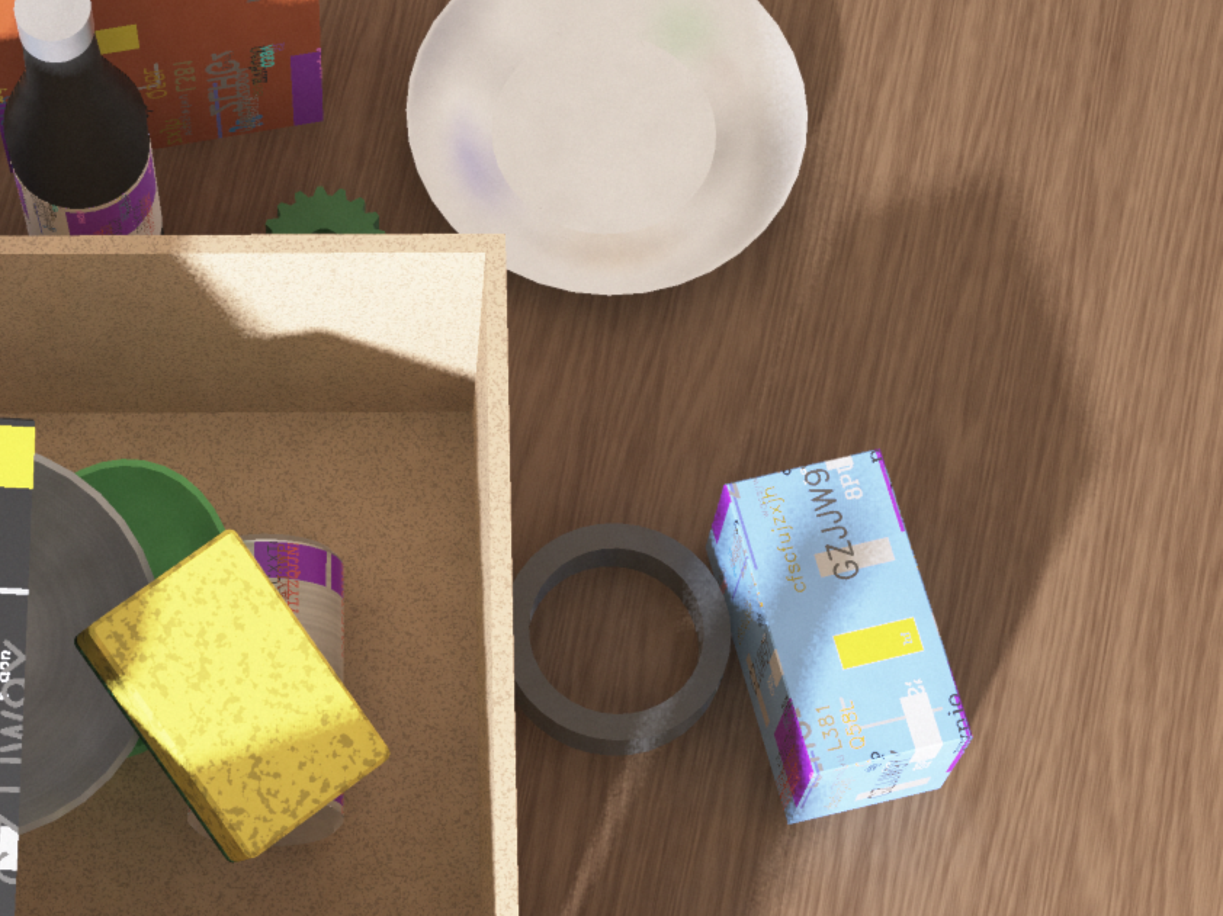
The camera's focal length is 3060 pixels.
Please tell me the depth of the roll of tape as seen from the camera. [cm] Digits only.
134
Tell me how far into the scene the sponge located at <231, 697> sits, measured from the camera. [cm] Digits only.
121
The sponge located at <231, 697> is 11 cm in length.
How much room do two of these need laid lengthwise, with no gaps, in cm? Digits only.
22
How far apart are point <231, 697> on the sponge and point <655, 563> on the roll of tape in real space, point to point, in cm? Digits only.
23
